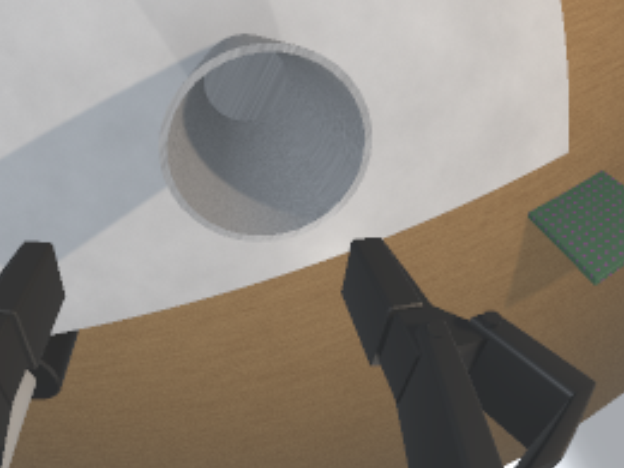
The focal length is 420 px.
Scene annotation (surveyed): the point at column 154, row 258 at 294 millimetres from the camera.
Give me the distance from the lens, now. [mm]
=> 294 millimetres.
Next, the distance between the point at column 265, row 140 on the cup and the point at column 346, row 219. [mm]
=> 106 millimetres.
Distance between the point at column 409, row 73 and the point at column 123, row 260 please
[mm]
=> 240 millimetres.
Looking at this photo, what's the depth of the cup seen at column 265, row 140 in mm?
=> 226 millimetres.
